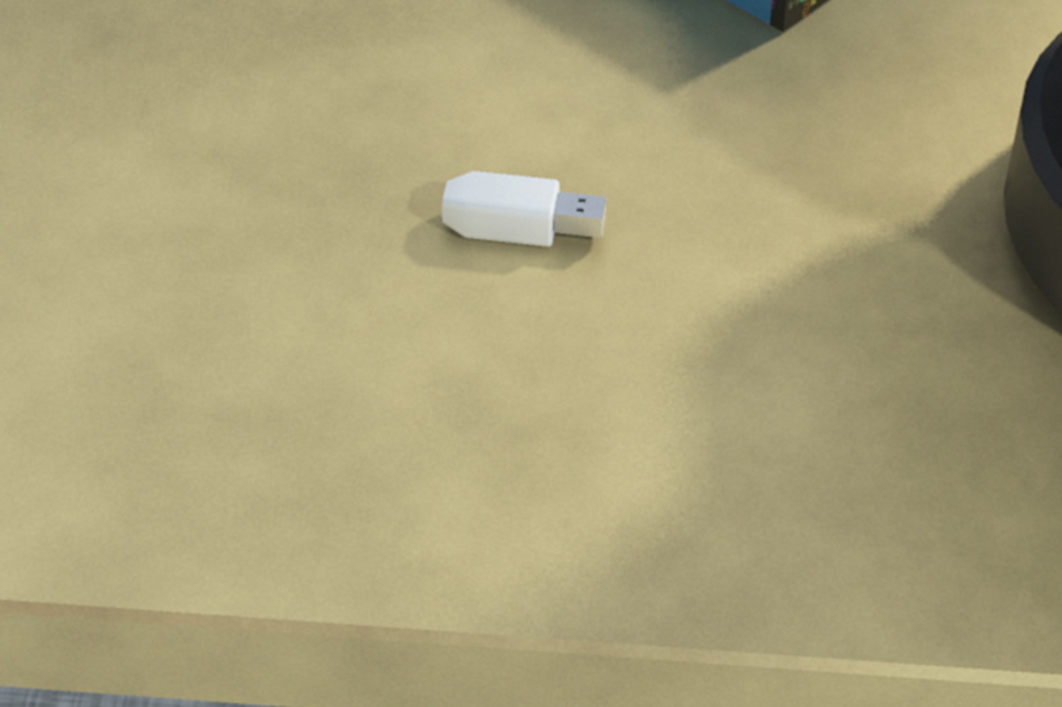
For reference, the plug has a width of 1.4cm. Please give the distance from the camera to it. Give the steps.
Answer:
Real size = 1.4 cm (given)
Edges: (520, 242), (527, 177)
Size in pixels = √((527 - 520)² + (242 - 177)²) = 65 px
Focal length ≈ 2490 px
Depth = focal length · real size / size in pixels = 2490 · 1.4 / 65 = 53.6 cm
